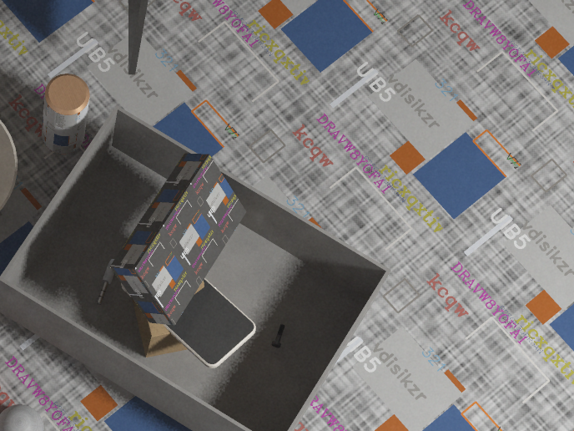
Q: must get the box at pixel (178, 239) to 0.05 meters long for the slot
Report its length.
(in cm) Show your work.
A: Depth ≈ 266.6 cm
Endpoints: (137, 304), (221, 172)
Apparent span = √((221 − 137)² + (304 − 172)²) = 156 px
Focal length ≈ 2310 px
Real span = depth × apparent span ÷ focal length = 266.6 × 156 ÷ 2310 = 18.0 cm
